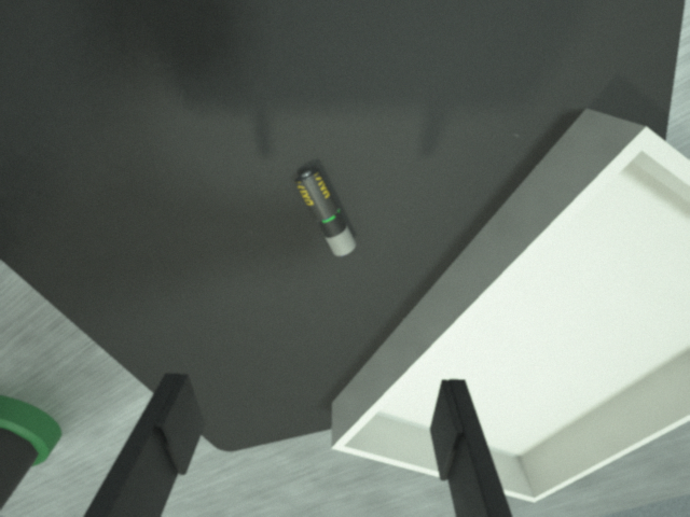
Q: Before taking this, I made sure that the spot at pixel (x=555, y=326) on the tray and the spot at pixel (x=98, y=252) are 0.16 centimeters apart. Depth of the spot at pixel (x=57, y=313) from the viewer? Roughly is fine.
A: About 24 centimeters
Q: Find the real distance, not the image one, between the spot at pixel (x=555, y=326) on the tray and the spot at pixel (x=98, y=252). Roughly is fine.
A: It looks closer to 31 centimeters, so I'd double-check that 0.16 centimeters.
